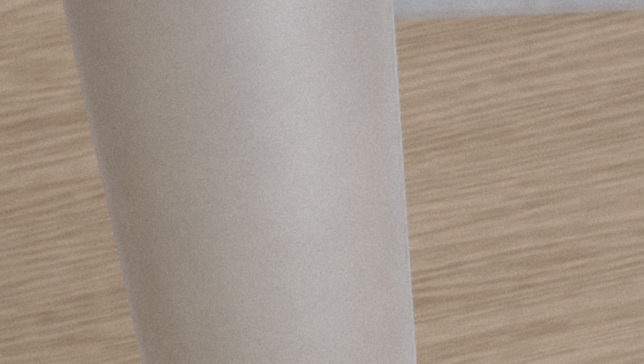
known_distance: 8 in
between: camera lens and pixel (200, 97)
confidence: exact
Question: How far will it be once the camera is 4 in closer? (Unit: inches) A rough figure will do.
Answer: Going by the figure you gave, it's 4 in.

